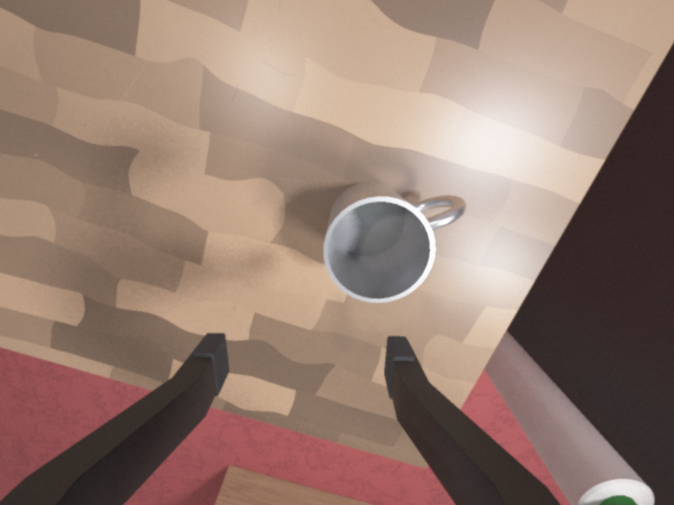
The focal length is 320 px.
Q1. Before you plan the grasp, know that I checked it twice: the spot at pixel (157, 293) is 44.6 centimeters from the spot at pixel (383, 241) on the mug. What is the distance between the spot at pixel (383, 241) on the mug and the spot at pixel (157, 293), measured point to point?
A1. 44.6 centimeters.

